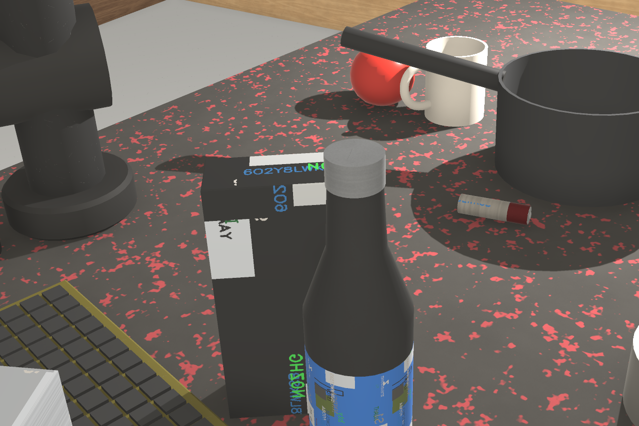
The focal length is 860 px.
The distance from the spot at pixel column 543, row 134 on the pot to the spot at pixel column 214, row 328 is 0.35 m.
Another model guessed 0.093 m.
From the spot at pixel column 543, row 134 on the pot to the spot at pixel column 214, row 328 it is 0.35 m.
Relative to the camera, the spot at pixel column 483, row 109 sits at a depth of 0.986 m.
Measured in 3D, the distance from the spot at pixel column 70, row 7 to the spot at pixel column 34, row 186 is 0.175 m.
